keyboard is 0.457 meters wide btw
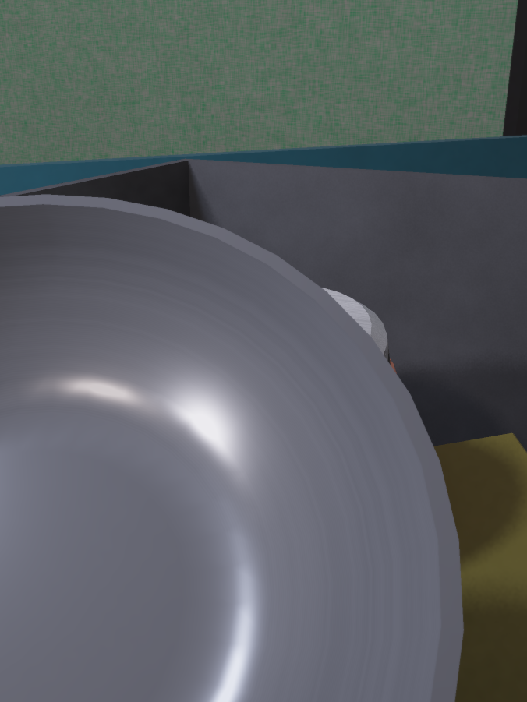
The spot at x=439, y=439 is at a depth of 0.382 meters.
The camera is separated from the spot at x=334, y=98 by 3.508 meters.
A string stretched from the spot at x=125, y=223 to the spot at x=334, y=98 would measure 3.565 meters.
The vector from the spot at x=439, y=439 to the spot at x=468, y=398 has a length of 0.028 meters.
